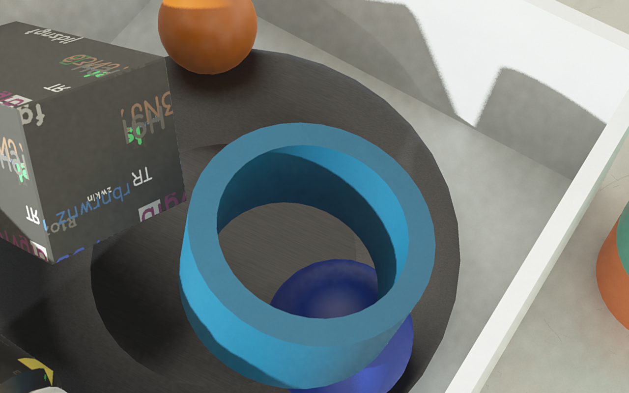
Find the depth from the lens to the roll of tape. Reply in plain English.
The roll of tape is at a depth of 404 mm.
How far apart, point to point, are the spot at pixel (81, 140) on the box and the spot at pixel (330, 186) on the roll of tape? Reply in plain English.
Measured point to point, the spot at pixel (81, 140) on the box and the spot at pixel (330, 186) on the roll of tape are 107 mm apart.
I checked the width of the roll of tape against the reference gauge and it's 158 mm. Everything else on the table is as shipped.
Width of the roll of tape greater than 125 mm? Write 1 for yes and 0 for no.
1
